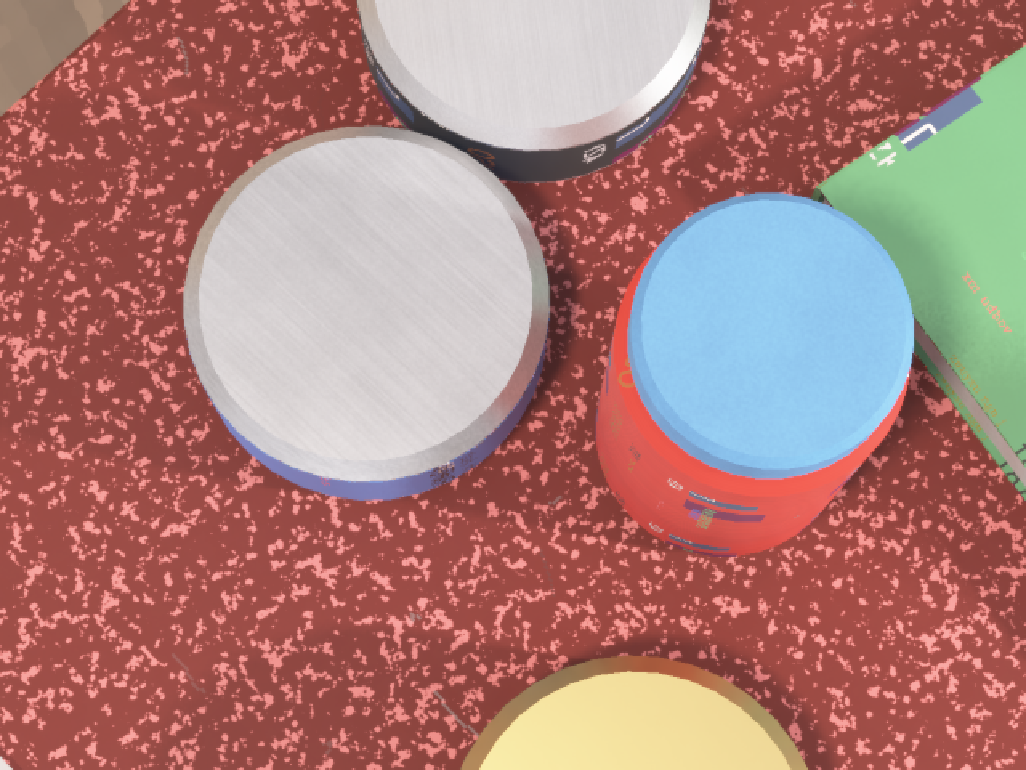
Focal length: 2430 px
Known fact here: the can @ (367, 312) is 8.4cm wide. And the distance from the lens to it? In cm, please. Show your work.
Actual size ≈ 8.4 cm, as given
Opposite edges: (185, 313), (549, 313)
Apparent size = 549 - 185 = 364 px
Distance = focal length × actual size / apparent size = 2430 × 8.4 / 364 = 56.1 cm
